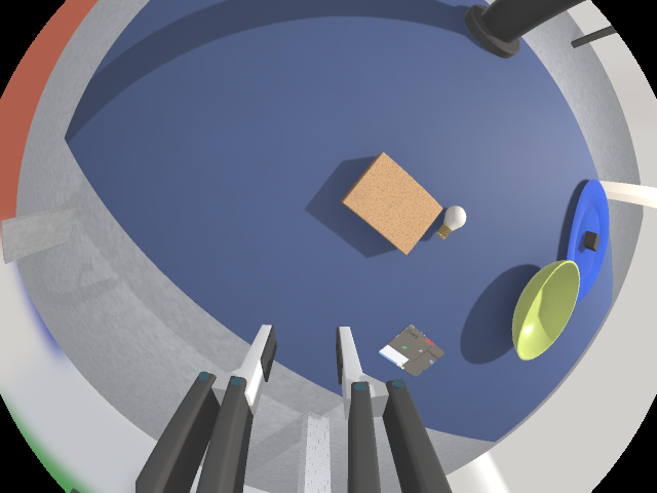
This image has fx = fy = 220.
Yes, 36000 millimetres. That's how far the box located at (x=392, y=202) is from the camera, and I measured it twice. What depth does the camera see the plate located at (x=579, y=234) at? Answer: 215 millimetres
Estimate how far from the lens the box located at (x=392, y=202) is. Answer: I think there's been a mix-up: it looks like 183 millimetres, not 36000 millimetres.
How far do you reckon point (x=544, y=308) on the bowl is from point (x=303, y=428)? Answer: 1703 millimetres
